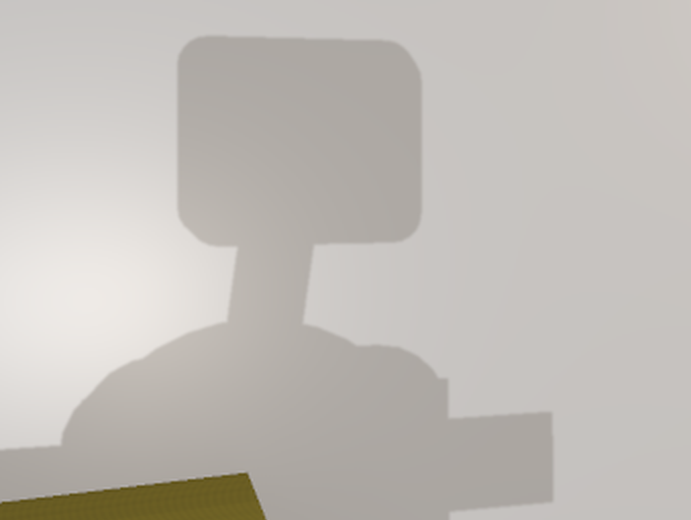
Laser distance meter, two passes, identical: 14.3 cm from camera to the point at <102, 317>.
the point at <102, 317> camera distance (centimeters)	14.3
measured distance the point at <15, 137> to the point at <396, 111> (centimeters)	5.7
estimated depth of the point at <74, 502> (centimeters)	13.8
